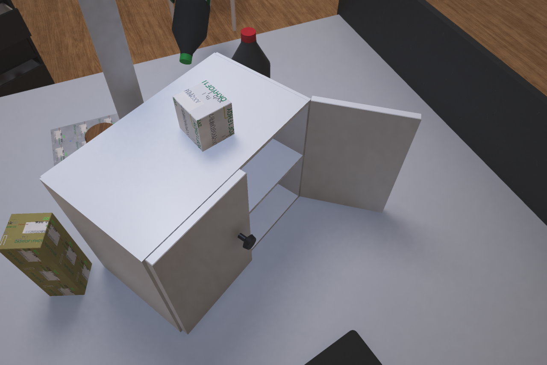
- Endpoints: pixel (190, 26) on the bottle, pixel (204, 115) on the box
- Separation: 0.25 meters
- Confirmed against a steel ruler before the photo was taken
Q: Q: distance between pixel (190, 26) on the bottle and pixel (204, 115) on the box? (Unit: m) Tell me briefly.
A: The distance from pixel (190, 26) on the bottle to pixel (204, 115) on the box is 0.25 meters.
